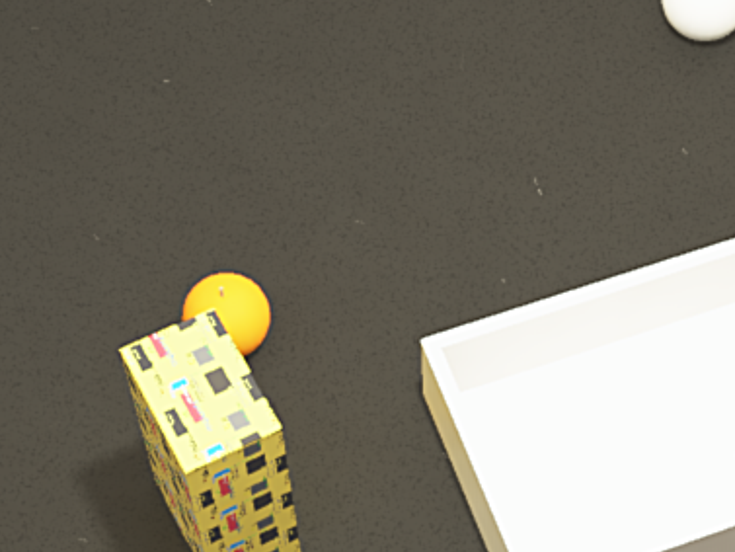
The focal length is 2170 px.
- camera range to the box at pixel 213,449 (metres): 1.31
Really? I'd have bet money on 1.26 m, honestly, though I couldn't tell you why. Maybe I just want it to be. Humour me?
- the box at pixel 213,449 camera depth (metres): 1.31
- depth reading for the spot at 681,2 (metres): 1.64
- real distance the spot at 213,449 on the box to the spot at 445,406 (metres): 0.21
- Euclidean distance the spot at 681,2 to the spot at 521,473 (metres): 0.4
